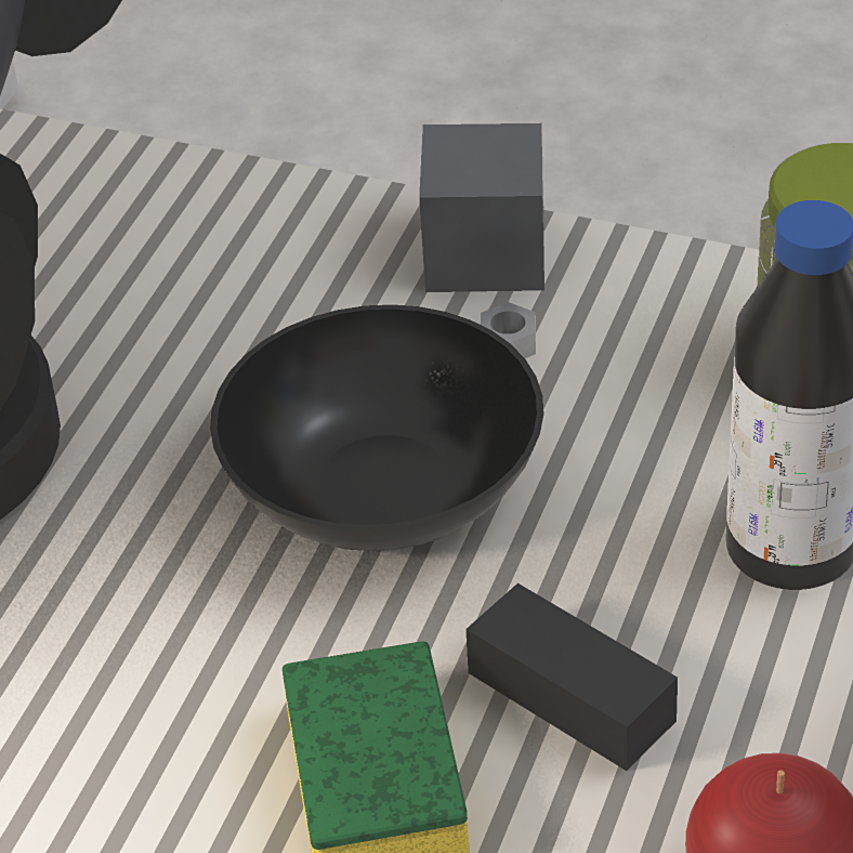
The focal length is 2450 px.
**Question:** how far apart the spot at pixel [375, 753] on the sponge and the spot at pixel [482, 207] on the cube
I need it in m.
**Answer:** Measured point to point, the spot at pixel [375, 753] on the sponge and the spot at pixel [482, 207] on the cube are 0.312 m apart.

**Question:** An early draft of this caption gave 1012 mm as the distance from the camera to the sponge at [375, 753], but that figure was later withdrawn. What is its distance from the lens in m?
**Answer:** The depth of the sponge at [375, 753] is 0.934 m.

